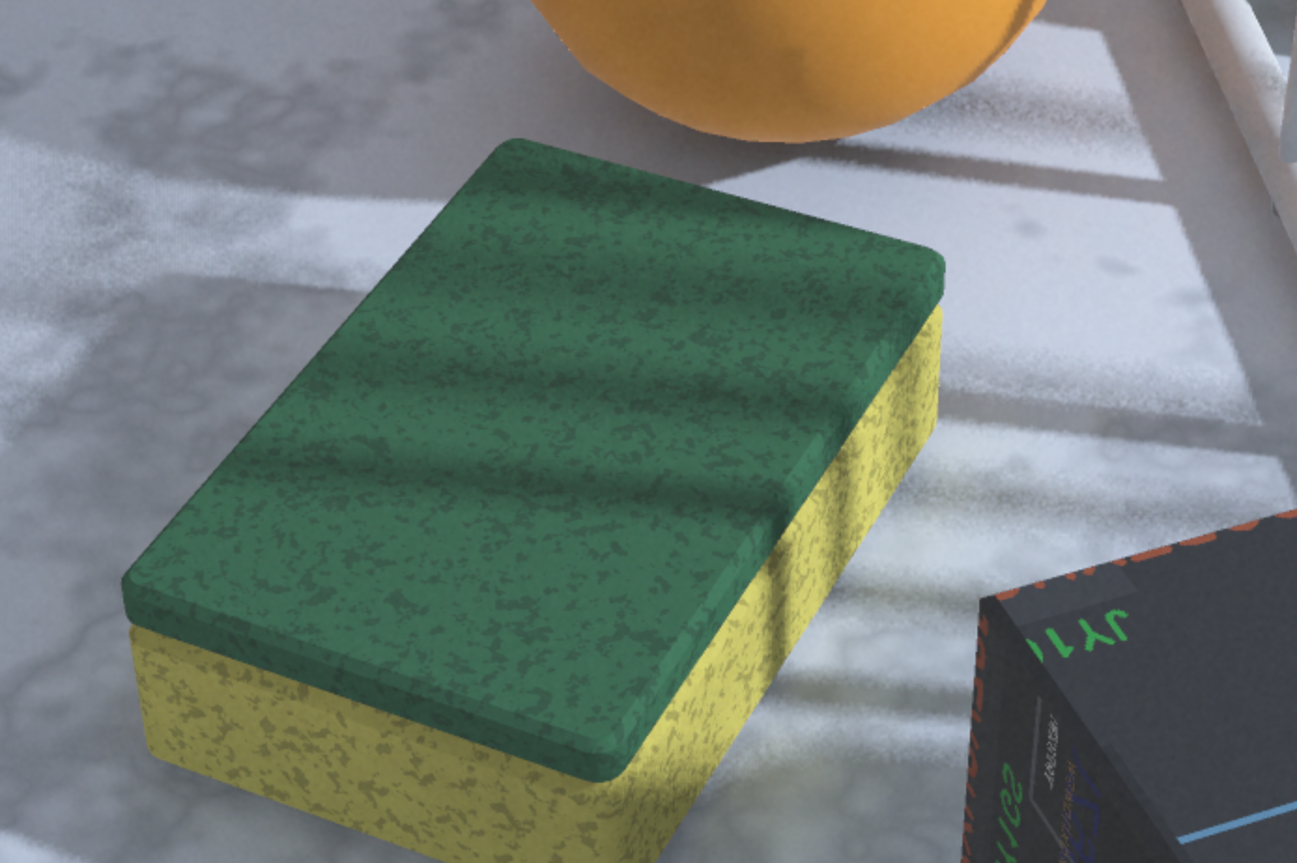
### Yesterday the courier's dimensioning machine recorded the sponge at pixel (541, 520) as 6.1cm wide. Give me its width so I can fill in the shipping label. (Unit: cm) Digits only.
6.1

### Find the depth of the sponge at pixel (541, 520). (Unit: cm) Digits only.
34.3

